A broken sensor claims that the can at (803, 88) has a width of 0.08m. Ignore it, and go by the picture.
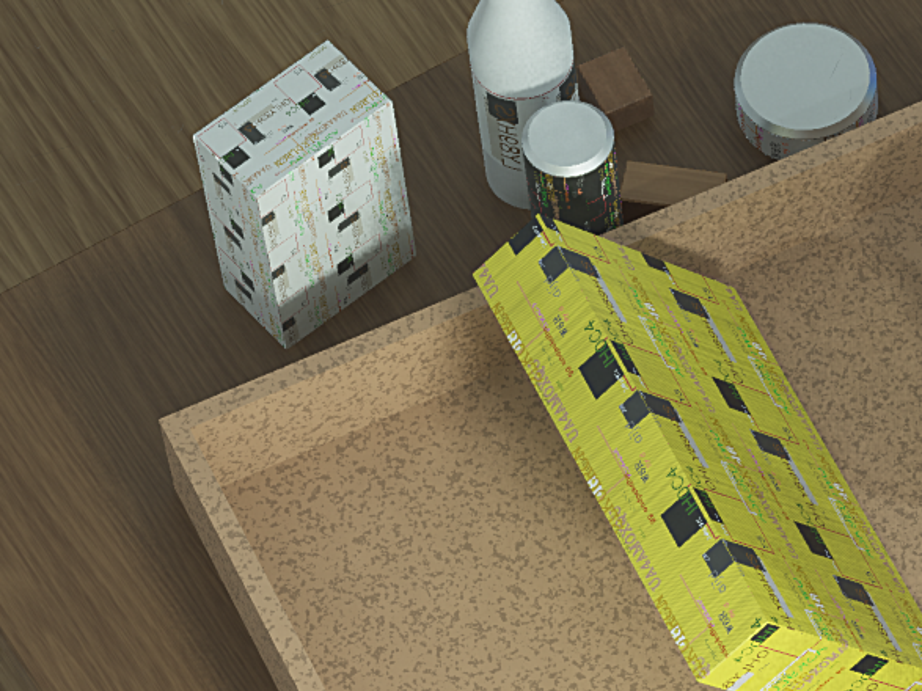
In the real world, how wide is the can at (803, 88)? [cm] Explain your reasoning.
Depth ≈ 381.5 cm
Edge pixels: (737, 111), (869, 55)
Span in the image = √((869 - 737)² + (111 - 55)²) = 143 px
Focal length ≈ 6410 px
Real span = depth × span in the image / focal length = 381.5 × 143 / 6410 = 8.5 cm
